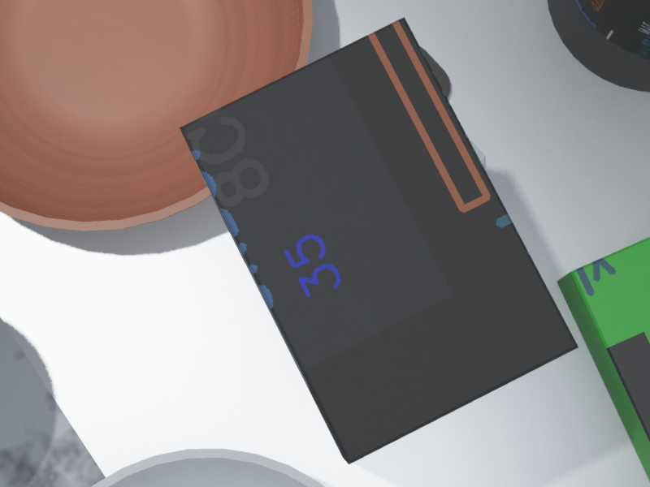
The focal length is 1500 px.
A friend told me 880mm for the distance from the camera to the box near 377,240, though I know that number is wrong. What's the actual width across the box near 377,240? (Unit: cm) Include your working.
Depth ≈ 36.7 cm
Opposite edges: (262, 297), (490, 180)
Span in pixels = √((490 - 262)² + (297 - 180)²) = 256 px
True span = depth × span in pixels / focal length = 36.7 × 256 / 1500 = 6.3 cm
